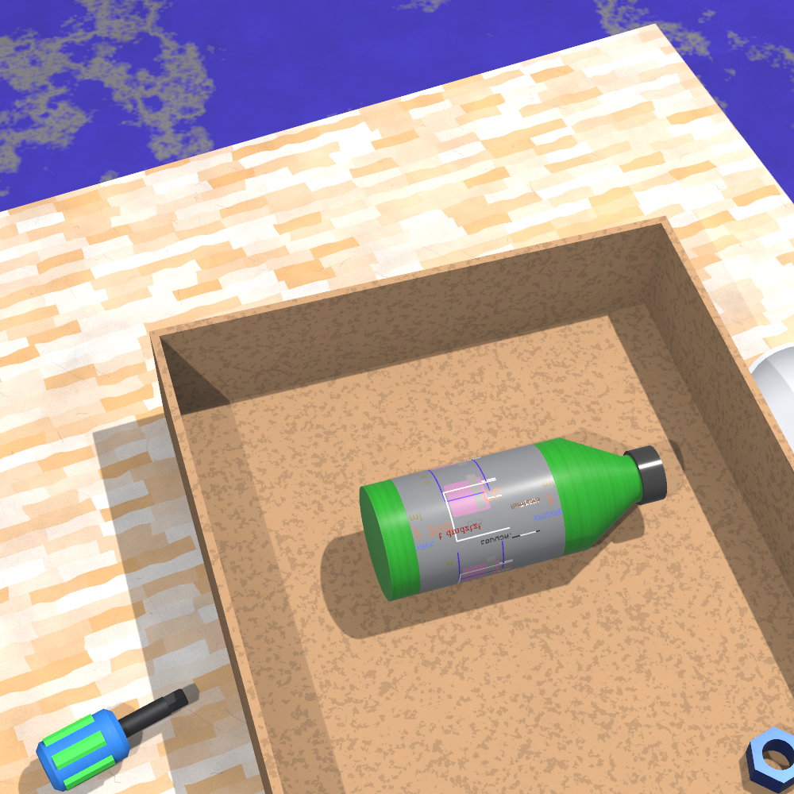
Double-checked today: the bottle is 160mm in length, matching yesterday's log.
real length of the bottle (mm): 160
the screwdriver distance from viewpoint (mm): 776
